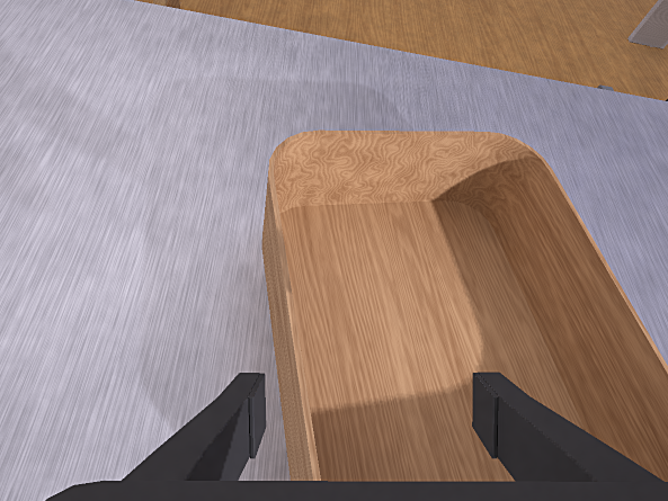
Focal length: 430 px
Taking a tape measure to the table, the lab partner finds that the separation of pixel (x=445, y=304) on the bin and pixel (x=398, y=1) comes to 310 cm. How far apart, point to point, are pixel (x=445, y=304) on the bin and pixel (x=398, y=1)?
310 cm
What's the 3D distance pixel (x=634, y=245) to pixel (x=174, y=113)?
64.5 cm
